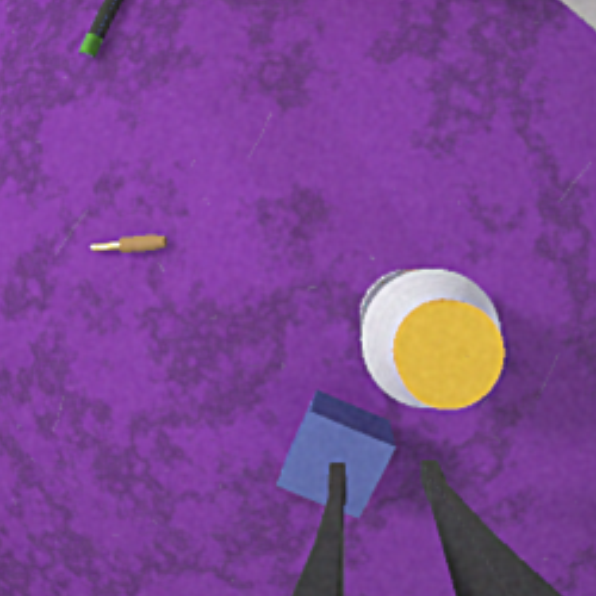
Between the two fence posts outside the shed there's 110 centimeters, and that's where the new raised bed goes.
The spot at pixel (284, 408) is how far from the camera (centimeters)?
23.4
